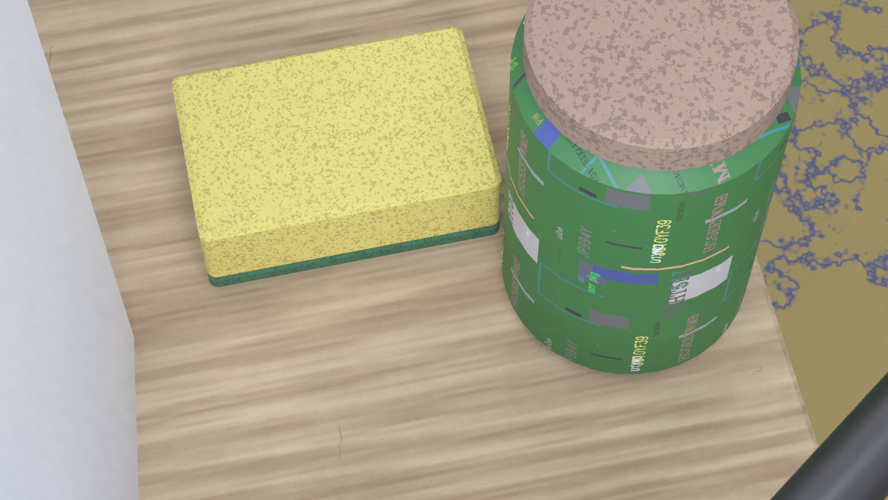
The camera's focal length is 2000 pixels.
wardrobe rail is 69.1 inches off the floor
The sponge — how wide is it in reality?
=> Around 3.9 inches.
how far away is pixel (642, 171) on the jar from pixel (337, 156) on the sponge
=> Around 5.5 inches.
